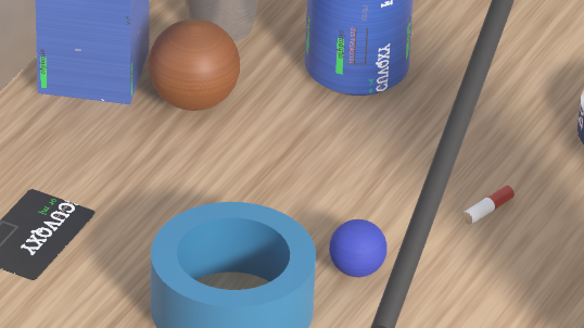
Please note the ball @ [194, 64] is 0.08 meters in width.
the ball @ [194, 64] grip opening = 0.08 meters
